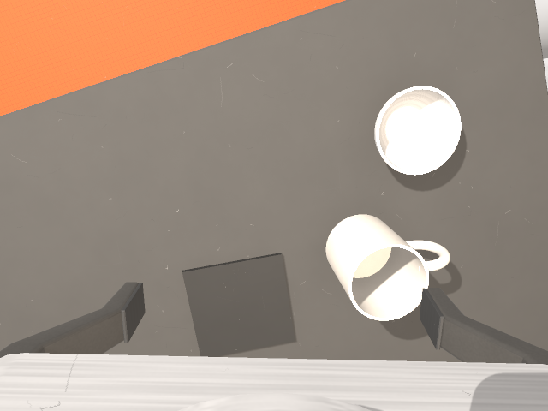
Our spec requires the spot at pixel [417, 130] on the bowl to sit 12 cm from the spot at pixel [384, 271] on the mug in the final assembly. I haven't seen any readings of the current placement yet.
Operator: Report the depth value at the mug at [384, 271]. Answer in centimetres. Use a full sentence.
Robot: Measured from the camera, the mug at [384, 271] is 51.2 cm away.
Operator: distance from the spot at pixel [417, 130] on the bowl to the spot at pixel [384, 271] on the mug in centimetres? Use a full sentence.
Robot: Measured in 3D, the distance from the spot at pixel [417, 130] on the bowl to the spot at pixel [384, 271] on the mug is 15.5 cm.
